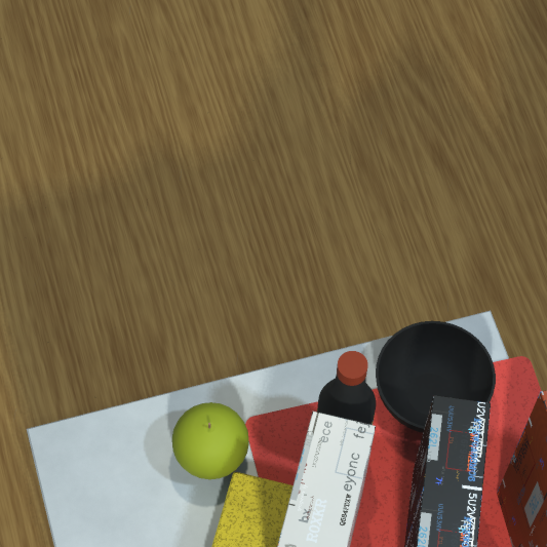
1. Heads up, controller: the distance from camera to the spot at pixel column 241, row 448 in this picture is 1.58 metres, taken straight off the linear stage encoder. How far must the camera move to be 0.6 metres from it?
0.98 metres.
